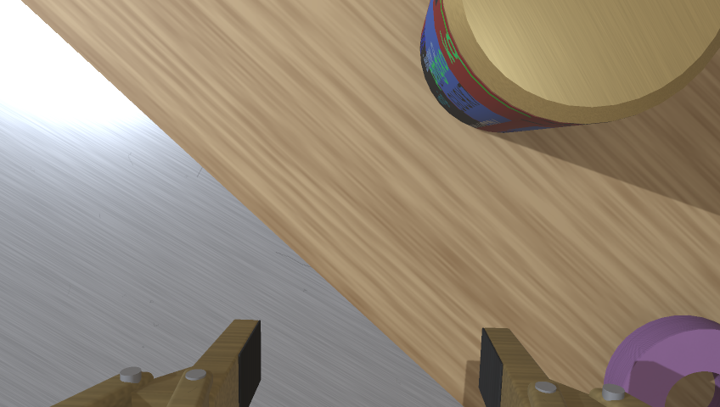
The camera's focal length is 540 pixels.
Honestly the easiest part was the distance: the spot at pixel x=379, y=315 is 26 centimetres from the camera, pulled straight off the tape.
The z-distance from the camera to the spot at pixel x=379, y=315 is 26 centimetres.
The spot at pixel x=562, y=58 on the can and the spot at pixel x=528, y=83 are 1 centimetre apart.
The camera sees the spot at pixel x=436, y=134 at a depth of 25 centimetres.
